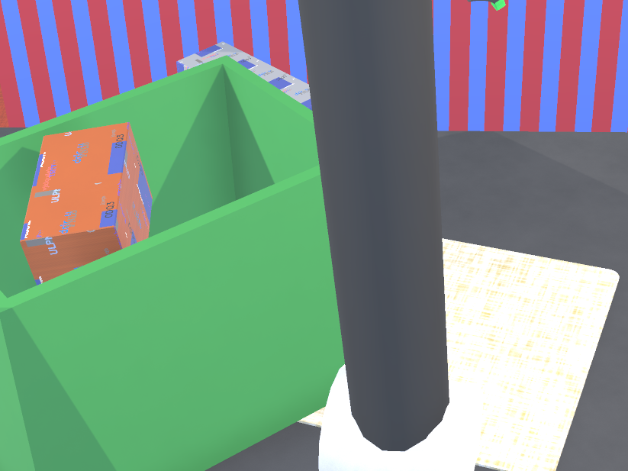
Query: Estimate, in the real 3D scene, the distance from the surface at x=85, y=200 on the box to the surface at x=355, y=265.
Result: 11in.
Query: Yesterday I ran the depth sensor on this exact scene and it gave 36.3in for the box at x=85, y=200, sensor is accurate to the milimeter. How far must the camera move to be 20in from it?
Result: 16.3in.
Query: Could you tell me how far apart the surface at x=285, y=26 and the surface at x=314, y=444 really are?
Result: 28.3in.
